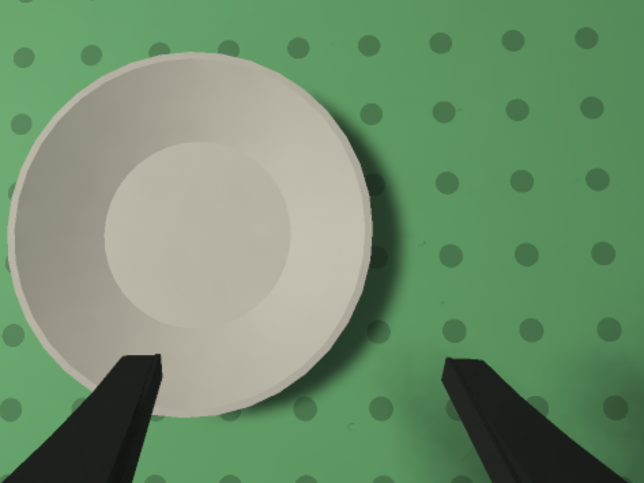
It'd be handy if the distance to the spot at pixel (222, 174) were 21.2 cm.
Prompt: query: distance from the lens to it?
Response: 21.5 cm

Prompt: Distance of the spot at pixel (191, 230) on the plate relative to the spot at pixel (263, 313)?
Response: 4.9 cm

